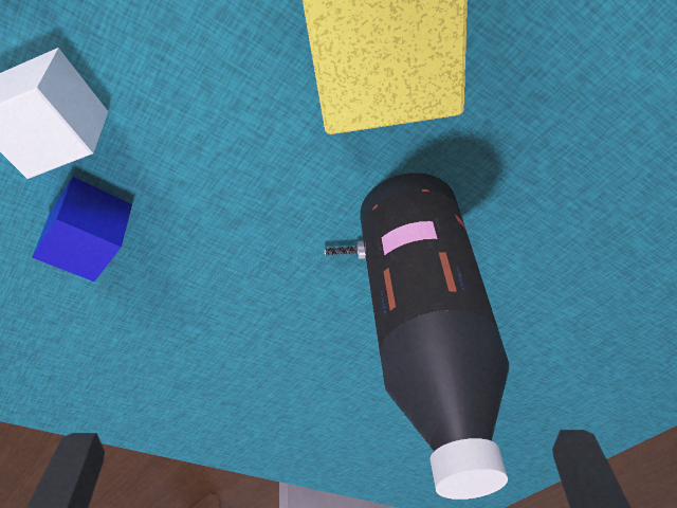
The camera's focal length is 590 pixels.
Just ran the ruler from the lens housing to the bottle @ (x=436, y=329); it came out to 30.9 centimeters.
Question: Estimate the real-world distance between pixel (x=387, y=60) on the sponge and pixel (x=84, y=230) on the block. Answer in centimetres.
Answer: 20.9

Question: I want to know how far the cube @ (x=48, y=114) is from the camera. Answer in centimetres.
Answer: 29.9

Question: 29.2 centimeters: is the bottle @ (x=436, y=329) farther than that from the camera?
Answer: Yes.

